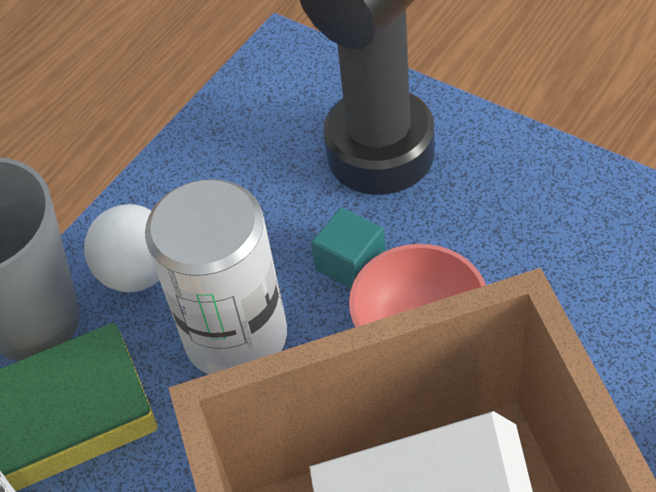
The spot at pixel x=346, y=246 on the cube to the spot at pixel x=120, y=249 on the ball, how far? About 14.1 cm
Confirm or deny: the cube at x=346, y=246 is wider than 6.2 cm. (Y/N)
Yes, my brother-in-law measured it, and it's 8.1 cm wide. Y
